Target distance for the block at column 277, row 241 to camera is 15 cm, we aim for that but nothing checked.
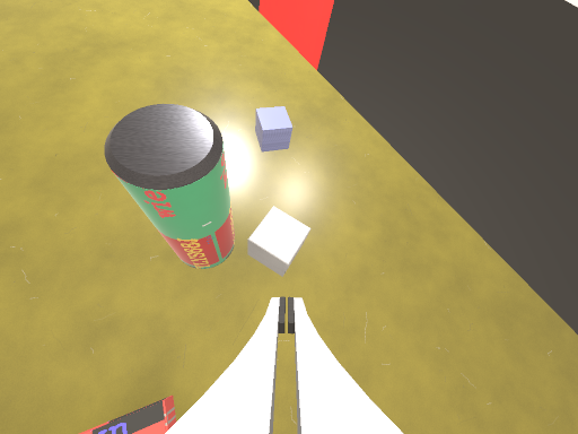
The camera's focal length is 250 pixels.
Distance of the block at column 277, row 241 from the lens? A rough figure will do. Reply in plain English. The depth at the block at column 277, row 241 is 20 cm.
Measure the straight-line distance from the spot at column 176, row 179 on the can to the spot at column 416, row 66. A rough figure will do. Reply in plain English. The straight-line distance between the spot at column 176, row 179 on the can and the spot at column 416, row 66 is 206 cm.
